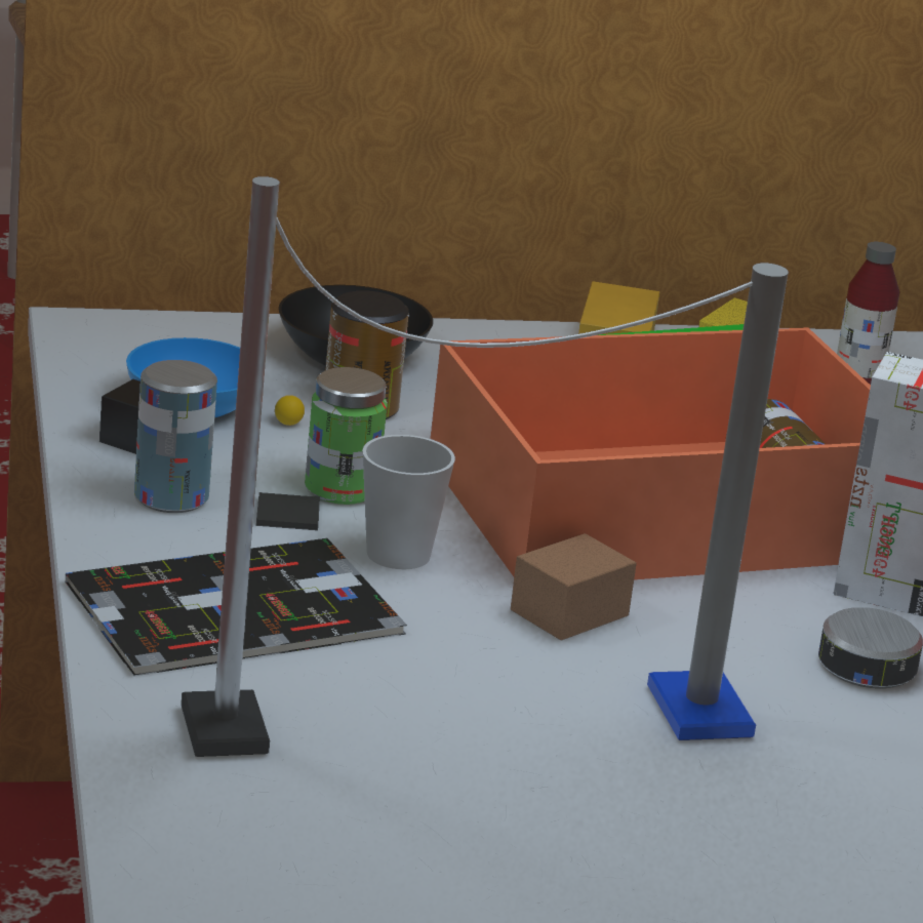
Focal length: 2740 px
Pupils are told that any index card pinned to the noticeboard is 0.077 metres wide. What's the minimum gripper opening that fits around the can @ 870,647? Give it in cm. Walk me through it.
Distance: about 229.0 cm
Edges: (820, 639), (920, 656)
Span in pixels = sqrt((920 - 820)^2 + (656 - 639)^2) = 101 px
Real span = distance * span in pixels / focal length = 229.0 * 101 / 2740 = 8.4 cm
